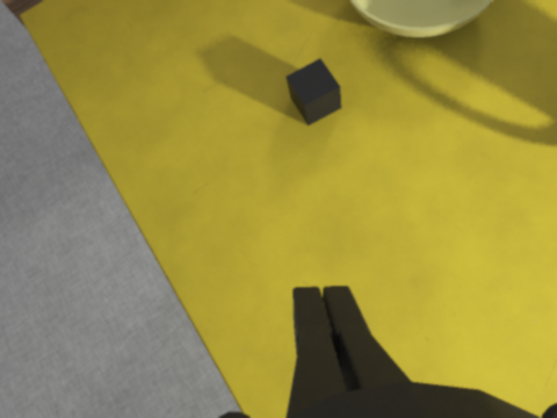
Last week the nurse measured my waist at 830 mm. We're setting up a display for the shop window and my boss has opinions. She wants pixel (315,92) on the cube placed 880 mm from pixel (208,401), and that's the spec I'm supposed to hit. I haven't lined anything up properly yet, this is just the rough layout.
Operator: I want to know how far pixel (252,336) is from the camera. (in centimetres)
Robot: 37.1 cm
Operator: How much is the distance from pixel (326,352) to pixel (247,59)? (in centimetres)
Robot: 39.8 cm
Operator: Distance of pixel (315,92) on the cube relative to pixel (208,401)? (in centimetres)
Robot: 98.4 cm
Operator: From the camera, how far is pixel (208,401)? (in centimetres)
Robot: 118.8 cm
